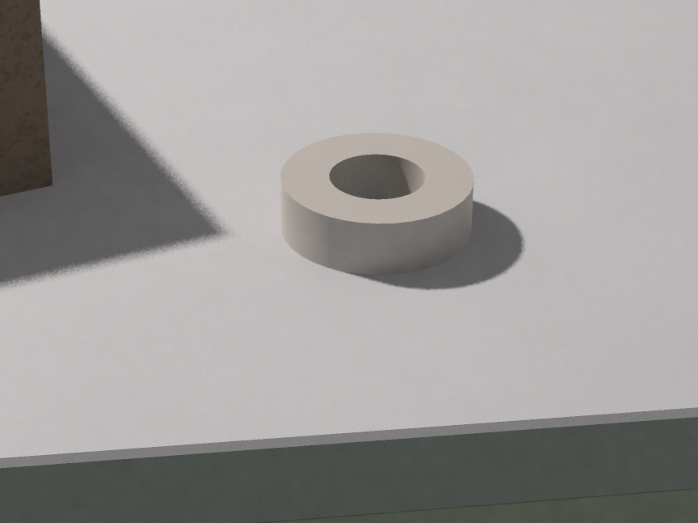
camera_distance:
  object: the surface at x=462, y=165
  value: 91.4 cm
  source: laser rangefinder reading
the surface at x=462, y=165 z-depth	91.4 cm
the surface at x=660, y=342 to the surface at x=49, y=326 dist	25.7 cm
